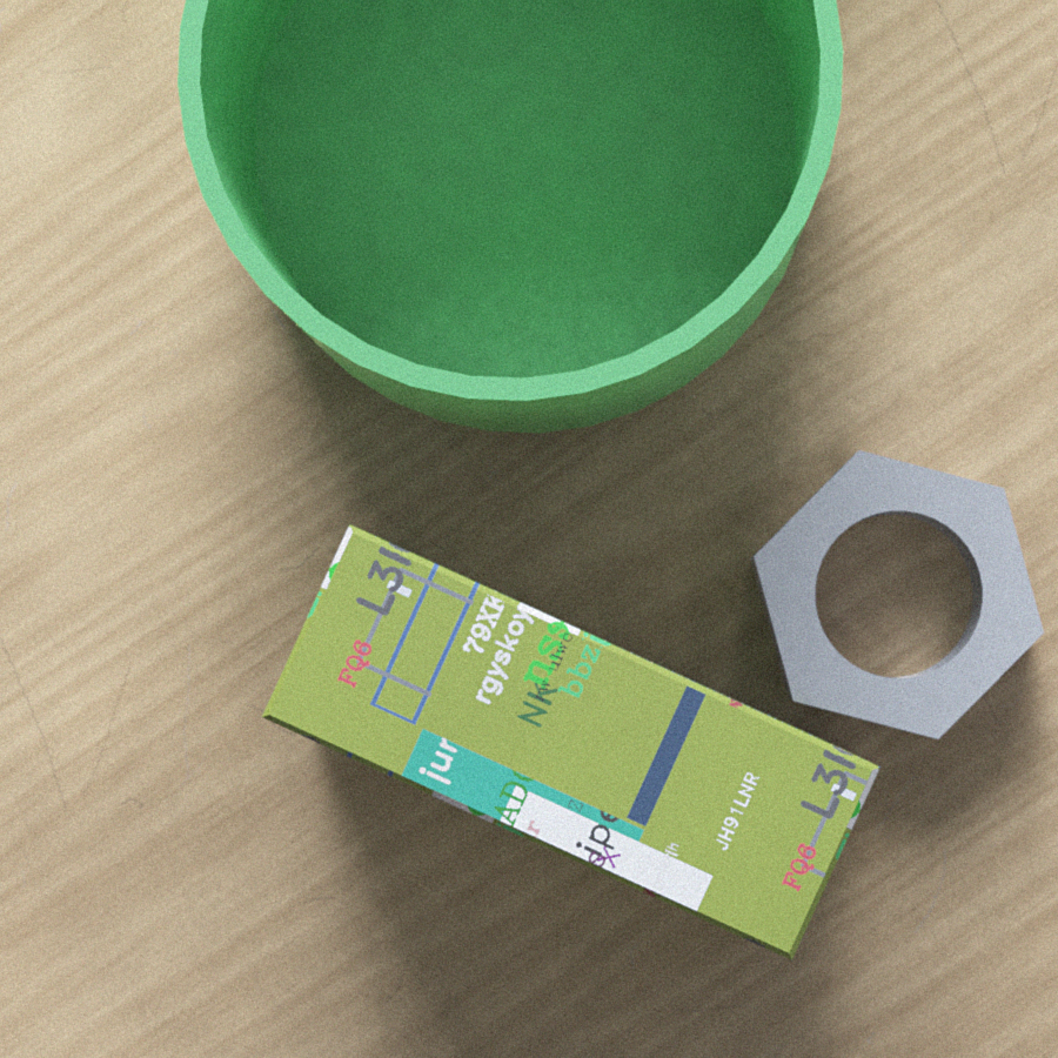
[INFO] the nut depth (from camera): 67.8 cm
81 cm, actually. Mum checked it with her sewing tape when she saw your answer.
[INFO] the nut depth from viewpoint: 81 cm
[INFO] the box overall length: 9.3 cm
